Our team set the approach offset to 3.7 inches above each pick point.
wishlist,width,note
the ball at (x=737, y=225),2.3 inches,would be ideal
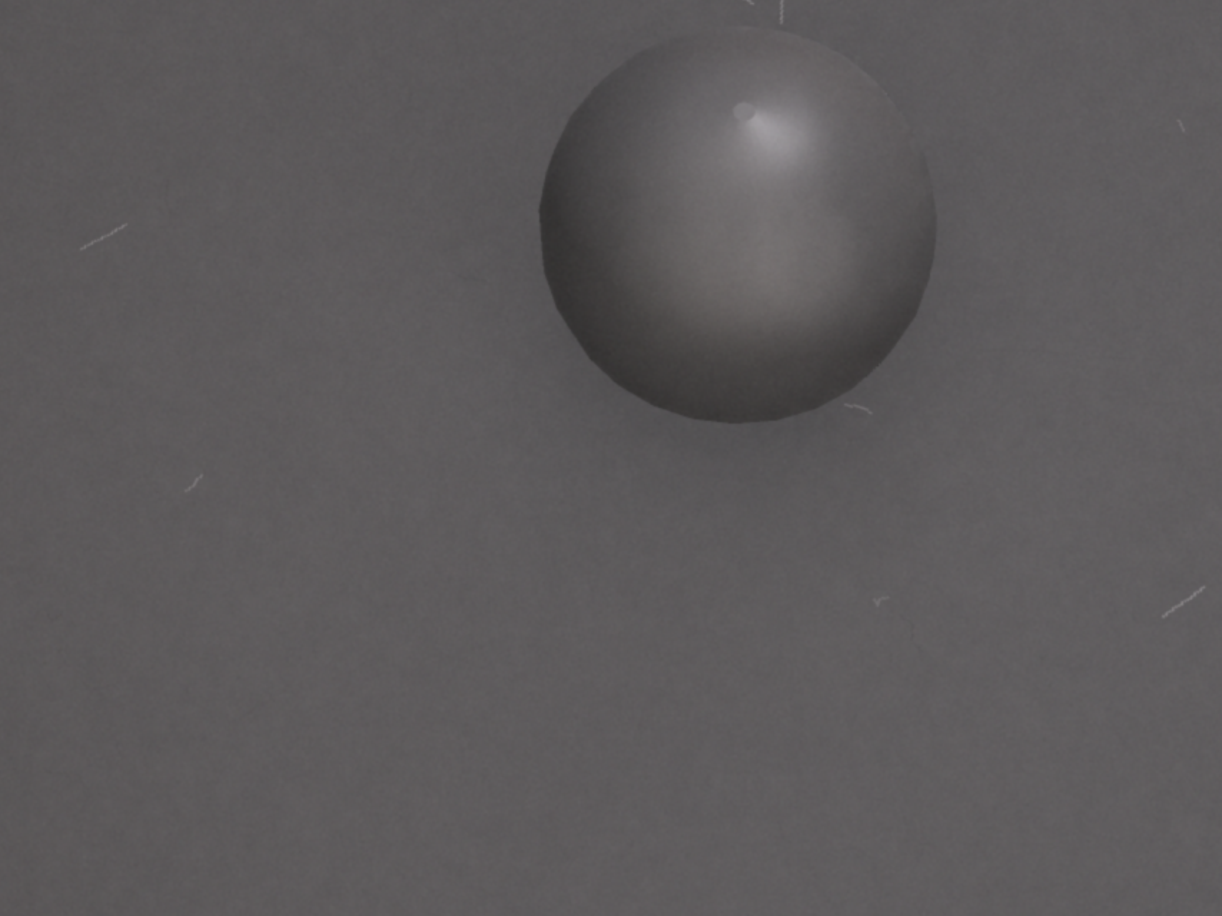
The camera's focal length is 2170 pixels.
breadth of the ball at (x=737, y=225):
2.5 inches.
